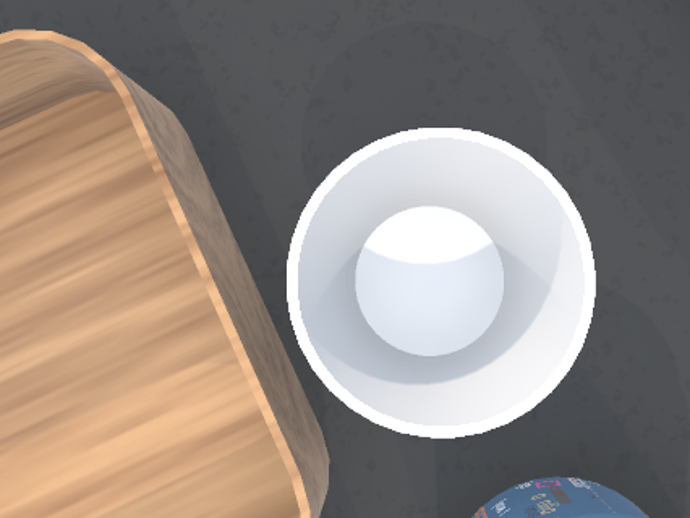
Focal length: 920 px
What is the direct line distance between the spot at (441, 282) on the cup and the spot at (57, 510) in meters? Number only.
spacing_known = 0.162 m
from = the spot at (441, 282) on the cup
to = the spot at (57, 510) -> 0.162
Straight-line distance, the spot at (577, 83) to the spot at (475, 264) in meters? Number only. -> 0.08
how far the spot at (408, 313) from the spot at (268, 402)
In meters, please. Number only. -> 0.088
